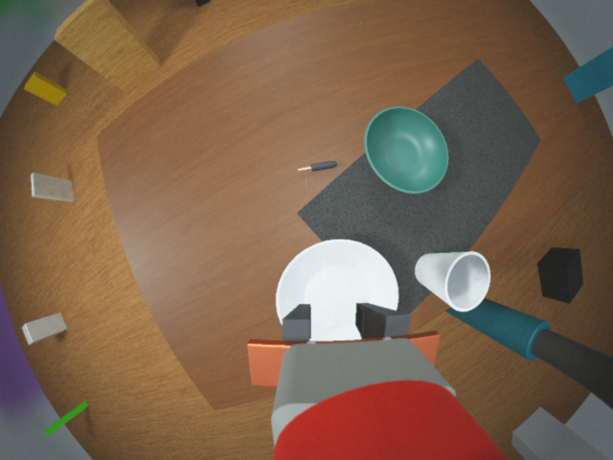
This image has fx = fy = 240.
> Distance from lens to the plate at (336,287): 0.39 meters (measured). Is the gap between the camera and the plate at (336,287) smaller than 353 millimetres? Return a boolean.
false
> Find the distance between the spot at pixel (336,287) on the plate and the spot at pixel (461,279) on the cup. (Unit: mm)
209 millimetres
